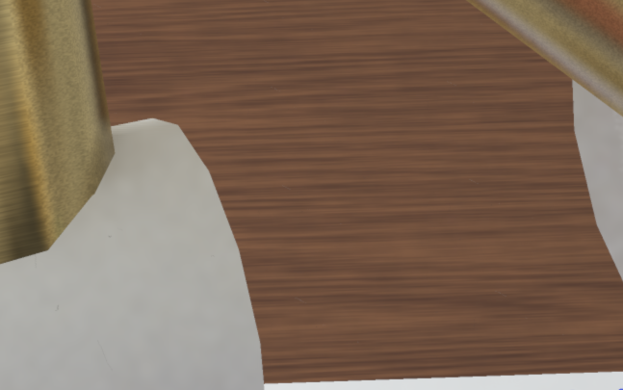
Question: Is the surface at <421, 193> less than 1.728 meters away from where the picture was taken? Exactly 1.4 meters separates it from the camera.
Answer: Yes

